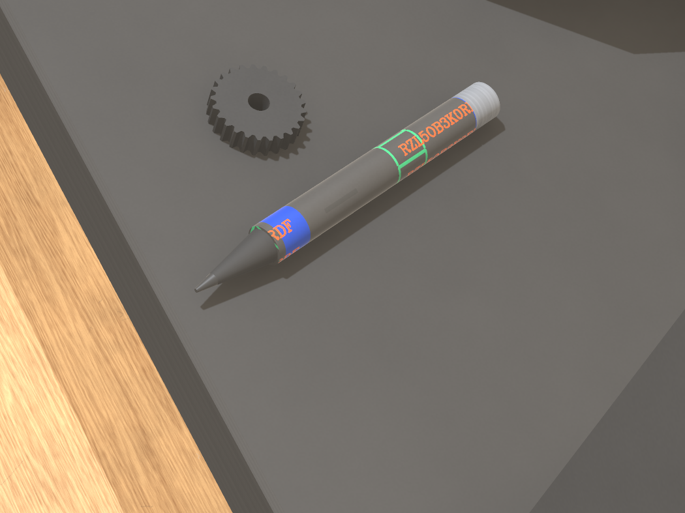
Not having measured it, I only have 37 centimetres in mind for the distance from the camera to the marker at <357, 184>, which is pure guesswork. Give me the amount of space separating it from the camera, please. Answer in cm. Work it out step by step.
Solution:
Physical span ≈ 1.3 cm
Endpoints: (333, 174), (357, 209)
Apparent span = √((357 - 333)² + (209 - 174)²) = 42 px
Focal length ≈ 1700 px
Distance from the camera = focal length × physical span / apparent span = 1700 × 1.3 / 42 = 52.6 cm
